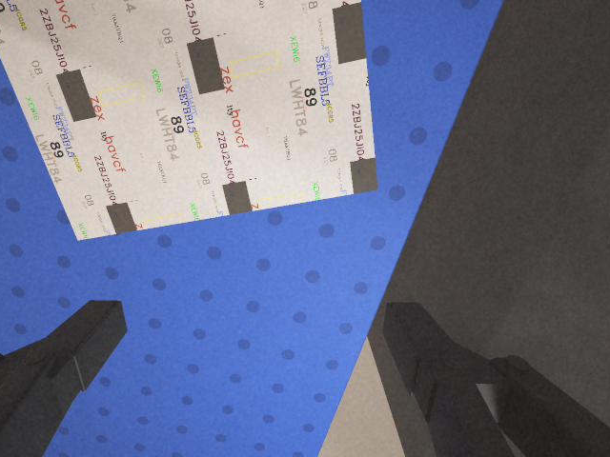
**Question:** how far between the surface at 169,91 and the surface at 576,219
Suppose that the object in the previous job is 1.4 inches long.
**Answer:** About 21.8 inches.

